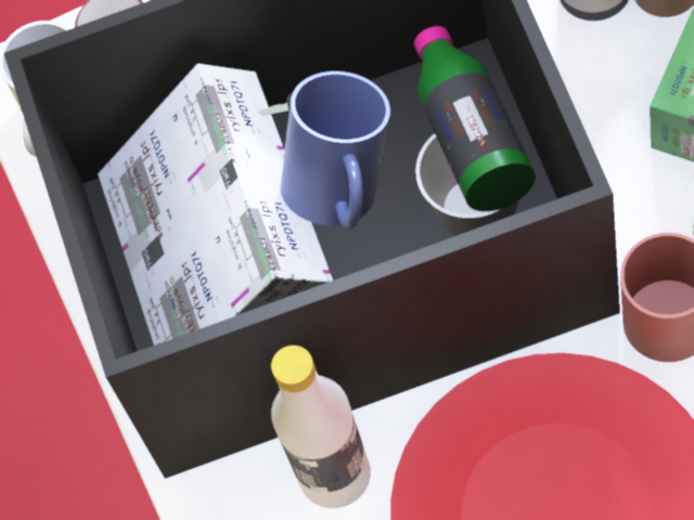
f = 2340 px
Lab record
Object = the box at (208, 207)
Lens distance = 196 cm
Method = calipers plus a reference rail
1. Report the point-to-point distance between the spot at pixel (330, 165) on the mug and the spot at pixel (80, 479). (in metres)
0.95 m
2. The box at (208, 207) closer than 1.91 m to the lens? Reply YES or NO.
NO
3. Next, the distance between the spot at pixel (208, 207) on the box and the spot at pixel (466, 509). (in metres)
0.33 m
